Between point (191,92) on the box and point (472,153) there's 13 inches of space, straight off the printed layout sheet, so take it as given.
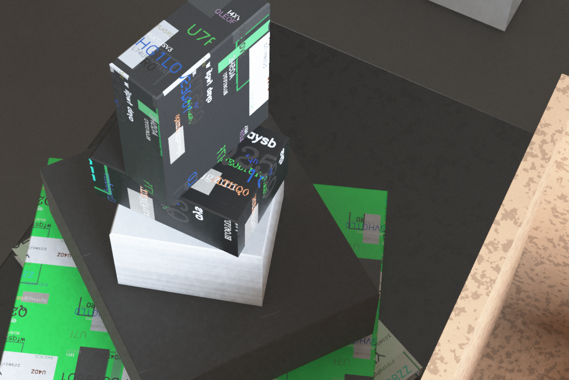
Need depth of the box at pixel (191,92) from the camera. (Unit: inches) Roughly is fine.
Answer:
22 inches
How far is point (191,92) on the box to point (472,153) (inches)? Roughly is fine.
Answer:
13 inches
